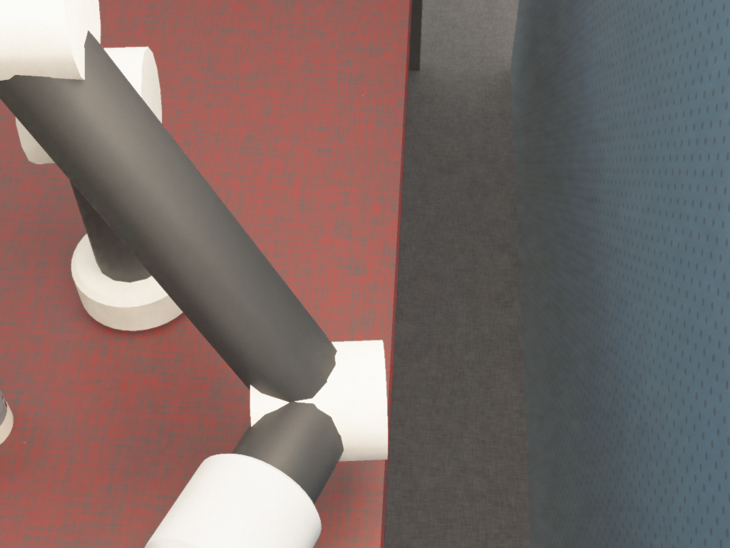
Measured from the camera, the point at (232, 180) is 82.8 cm away.
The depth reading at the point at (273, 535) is 49.5 cm.
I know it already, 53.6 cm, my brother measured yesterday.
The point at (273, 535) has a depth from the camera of 53.6 cm.
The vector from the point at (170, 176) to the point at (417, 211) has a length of 145.6 cm.
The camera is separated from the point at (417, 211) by 197.5 cm.
